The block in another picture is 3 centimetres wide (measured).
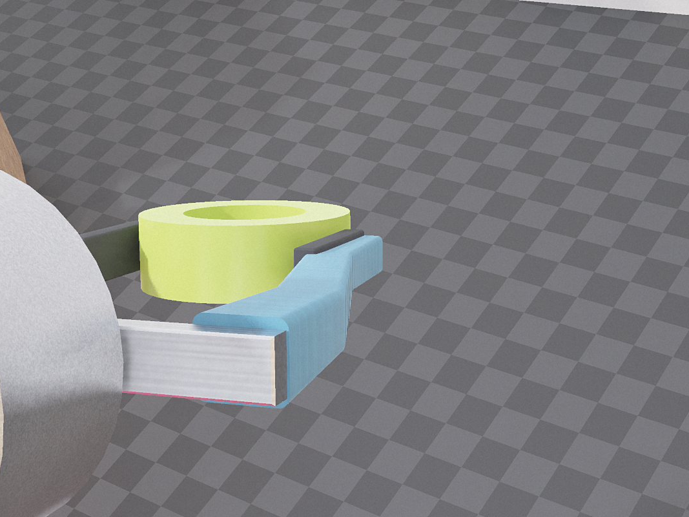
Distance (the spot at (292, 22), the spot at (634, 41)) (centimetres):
62
